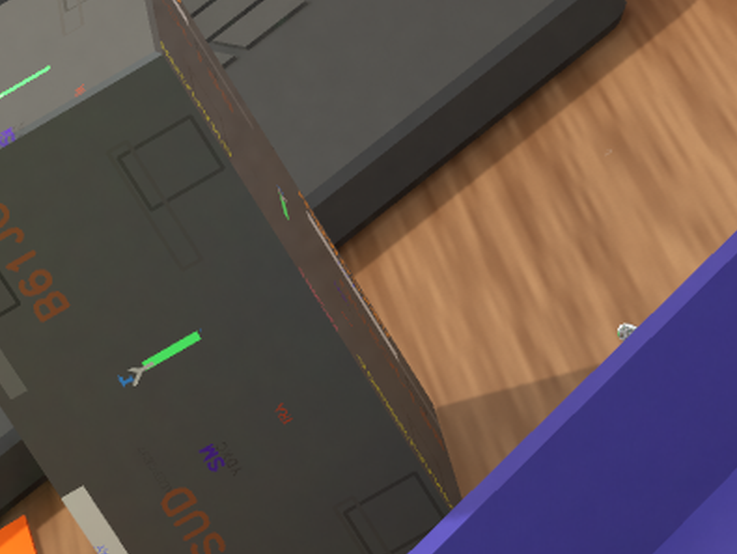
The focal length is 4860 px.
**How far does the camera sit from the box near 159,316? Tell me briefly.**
73.5 centimeters, roughly.

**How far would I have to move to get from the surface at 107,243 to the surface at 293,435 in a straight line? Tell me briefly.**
4.3 centimeters

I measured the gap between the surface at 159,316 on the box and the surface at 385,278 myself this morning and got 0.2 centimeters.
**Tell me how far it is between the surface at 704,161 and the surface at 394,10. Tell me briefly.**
12.3 centimeters

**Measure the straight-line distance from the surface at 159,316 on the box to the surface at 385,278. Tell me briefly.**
0.2 centimeters can't be right. It looks like about 14.3 centimeters.

